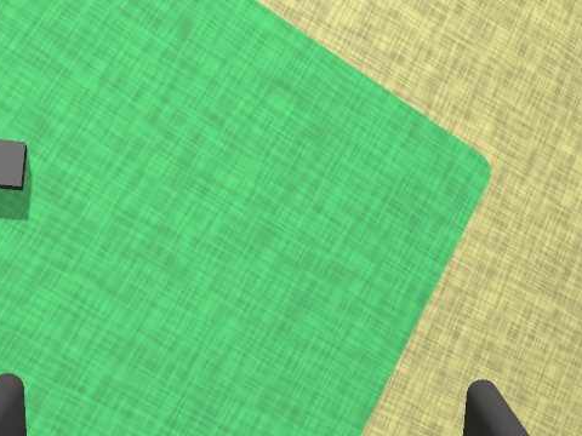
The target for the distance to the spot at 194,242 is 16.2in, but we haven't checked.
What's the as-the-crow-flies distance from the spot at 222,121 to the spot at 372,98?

about 4.2in

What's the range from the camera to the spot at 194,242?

about 18.5in

